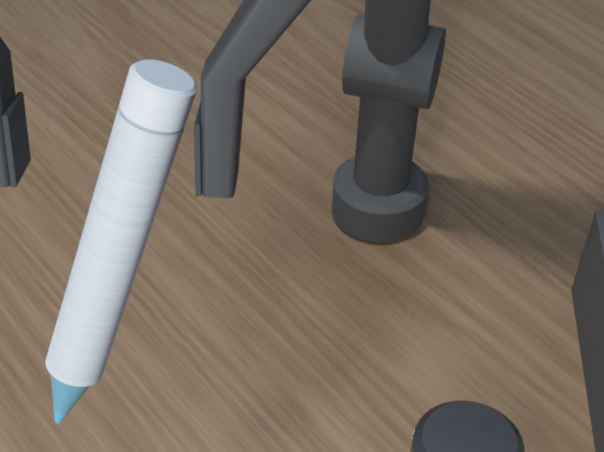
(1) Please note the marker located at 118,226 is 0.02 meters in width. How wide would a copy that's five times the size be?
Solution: 0.1 meters.
